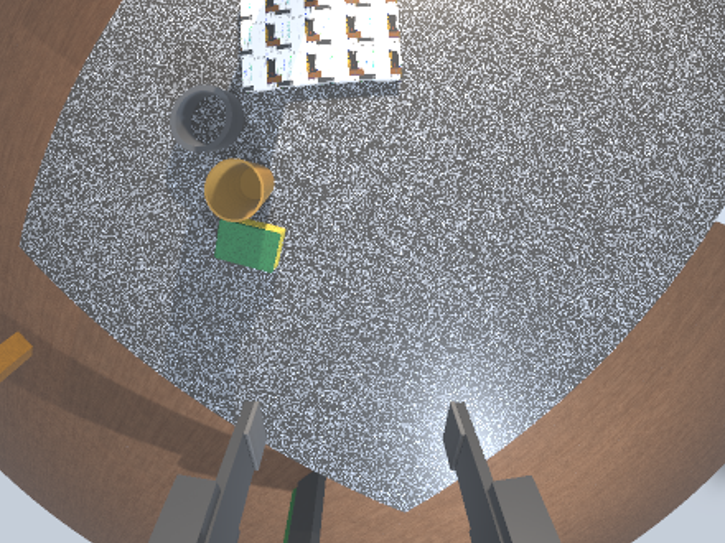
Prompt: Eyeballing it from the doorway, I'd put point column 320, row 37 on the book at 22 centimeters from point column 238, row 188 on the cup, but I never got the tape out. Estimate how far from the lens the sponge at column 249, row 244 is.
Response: approximately 46.8 centimeters

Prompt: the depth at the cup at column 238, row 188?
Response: approximately 46.7 centimeters

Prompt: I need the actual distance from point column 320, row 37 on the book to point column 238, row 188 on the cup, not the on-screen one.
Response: approximately 23.8 centimeters

